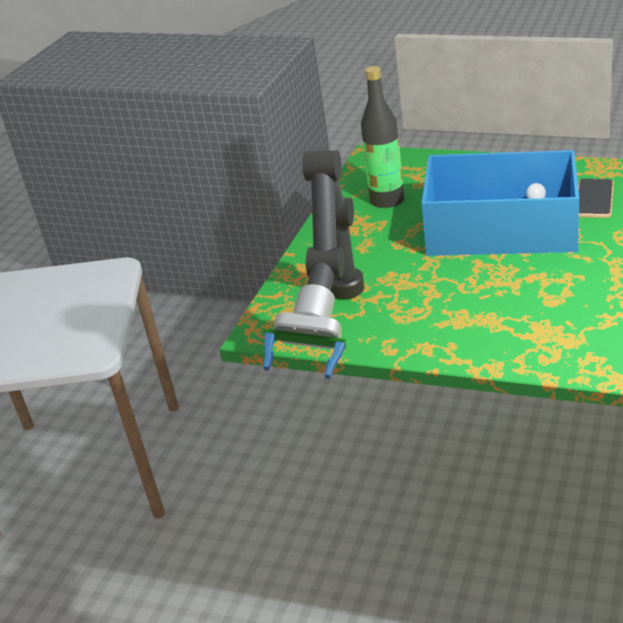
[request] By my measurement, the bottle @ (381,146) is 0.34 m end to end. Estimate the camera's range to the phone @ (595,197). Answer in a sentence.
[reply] The camera sees the phone @ (595,197) at a depth of 2.4 m.
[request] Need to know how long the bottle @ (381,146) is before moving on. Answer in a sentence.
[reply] The true length of the bottle @ (381,146), not its pixel size, is 0.34 m.
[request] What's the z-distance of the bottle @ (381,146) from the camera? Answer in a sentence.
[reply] The camera sees the bottle @ (381,146) at a depth of 2.36 m.
